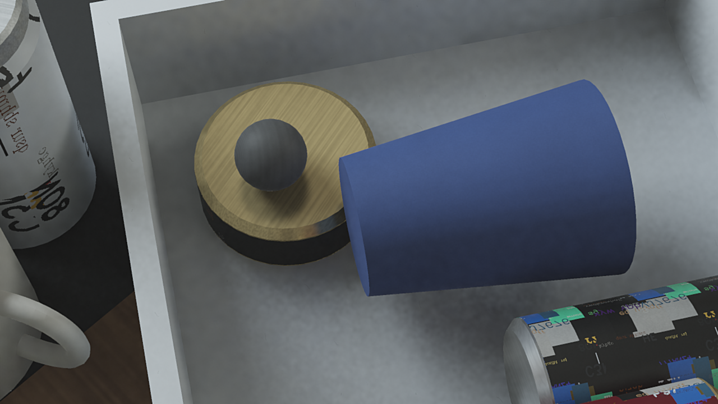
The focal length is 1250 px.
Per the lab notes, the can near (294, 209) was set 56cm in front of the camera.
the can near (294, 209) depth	56cm
